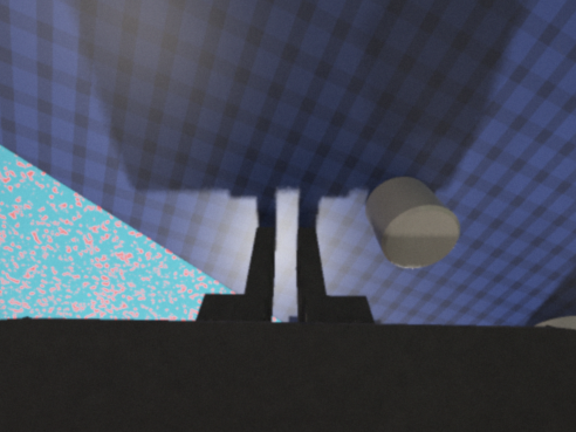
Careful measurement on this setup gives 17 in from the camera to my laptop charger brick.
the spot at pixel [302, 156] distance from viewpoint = 4.5 in
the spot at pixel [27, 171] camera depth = 4.5 in
